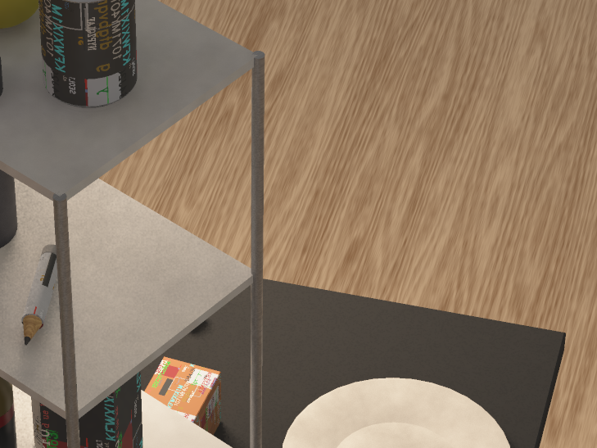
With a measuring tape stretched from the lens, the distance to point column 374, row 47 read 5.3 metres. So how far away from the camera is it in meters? 5.3 metres
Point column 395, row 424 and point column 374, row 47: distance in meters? 2 metres
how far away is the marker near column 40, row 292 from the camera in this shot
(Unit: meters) 2.7 metres
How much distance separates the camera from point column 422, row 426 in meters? 3.4 metres
